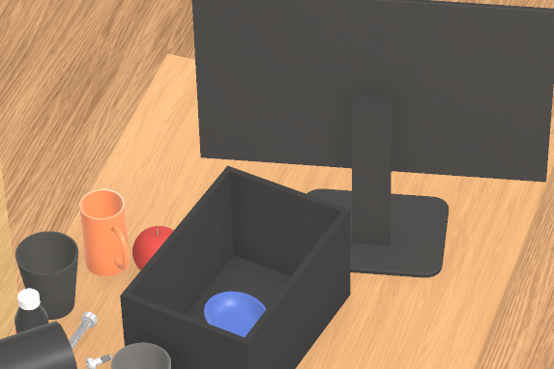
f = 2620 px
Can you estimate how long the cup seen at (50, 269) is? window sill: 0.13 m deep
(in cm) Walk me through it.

Depth ≈ 378.0 cm
Opposite edges: (46, 231), (46, 312)
Span in pixels = 312 - 231 = 81 px
Physical span = depth * span in pixels / focal length = 378.0 * 81 / 2620 = 11.7 cm
